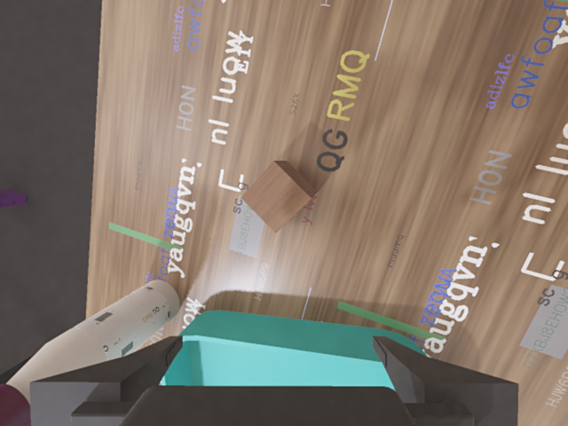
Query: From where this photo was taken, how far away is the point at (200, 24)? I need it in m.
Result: ~0.209 meters
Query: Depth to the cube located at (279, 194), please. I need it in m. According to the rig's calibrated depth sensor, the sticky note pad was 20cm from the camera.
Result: ~0.182 meters
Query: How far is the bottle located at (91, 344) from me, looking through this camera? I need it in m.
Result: ~0.182 meters
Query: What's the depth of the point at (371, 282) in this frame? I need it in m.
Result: ~0.213 meters
